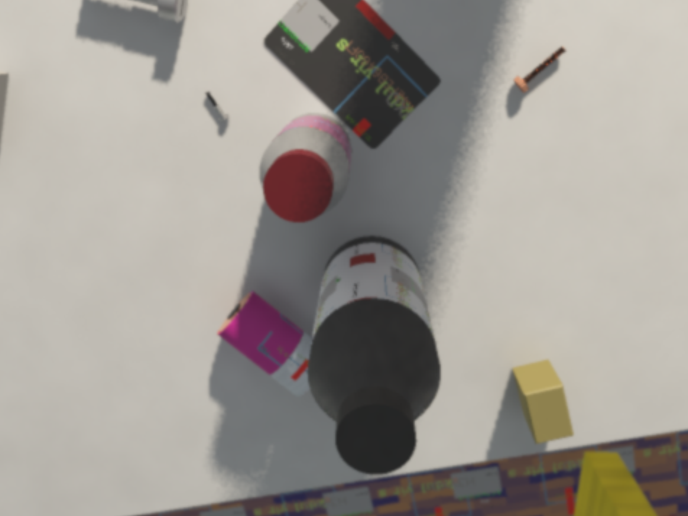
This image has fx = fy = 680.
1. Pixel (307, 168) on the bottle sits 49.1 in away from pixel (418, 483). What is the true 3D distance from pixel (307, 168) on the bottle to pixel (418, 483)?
49.1 in
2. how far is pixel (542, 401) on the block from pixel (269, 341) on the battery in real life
6.3 in
